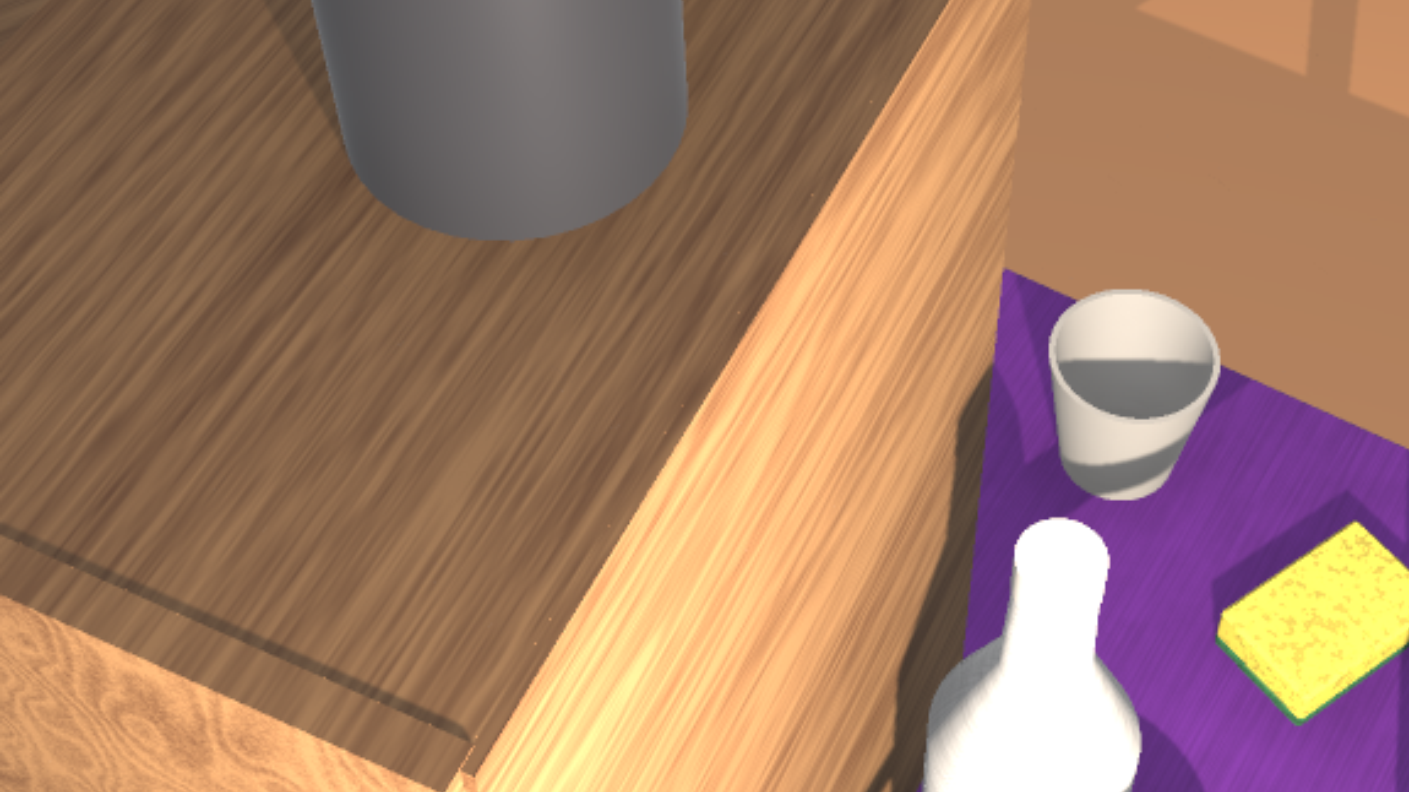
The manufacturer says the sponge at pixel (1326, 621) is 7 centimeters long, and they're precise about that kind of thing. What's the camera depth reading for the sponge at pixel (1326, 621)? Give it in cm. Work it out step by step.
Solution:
Real span = 7.0 cm, as given
Edge pixels: (1250, 677), (1402, 566)
Apparent span = sqrt((1402 - 1250)^2 + (677 - 566)^2) = 188 px
Focal length ≈ 2250 px
Distance = focal length * real span / apparent span = 2250 * 7.0 / 188 = 83.8 cm
